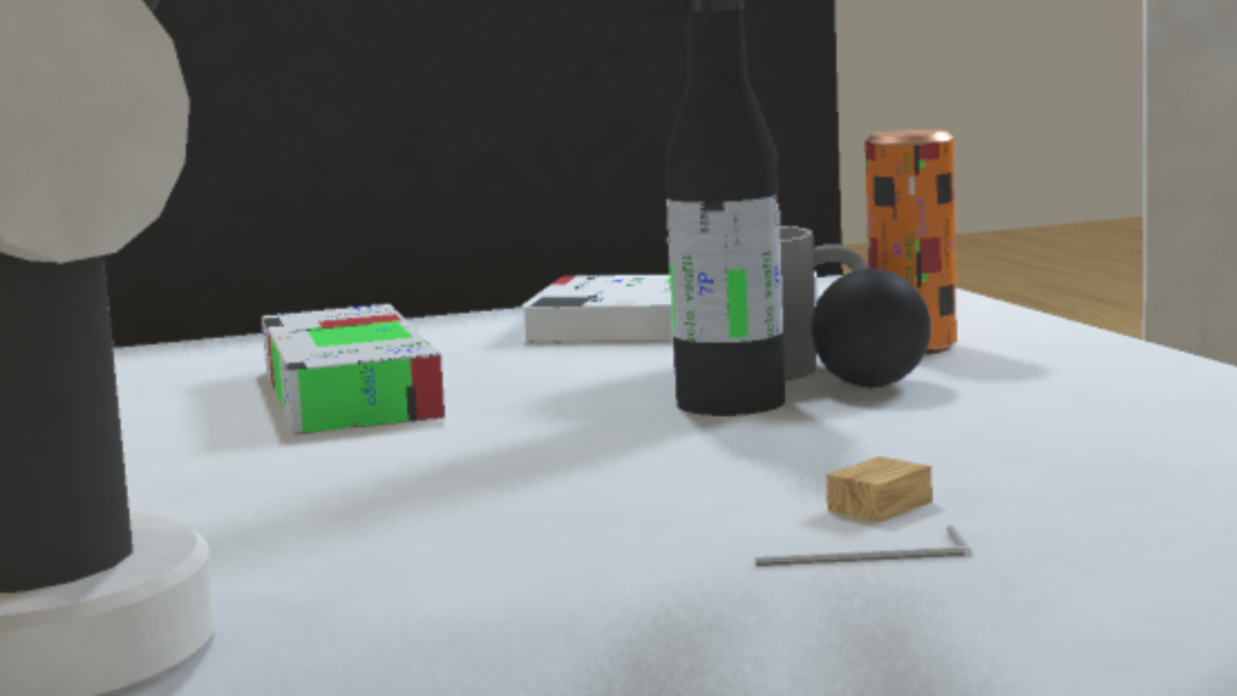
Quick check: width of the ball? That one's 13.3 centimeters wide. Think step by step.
Real span = 13.3 cm (as stated)
So the width is 13.3 cm.
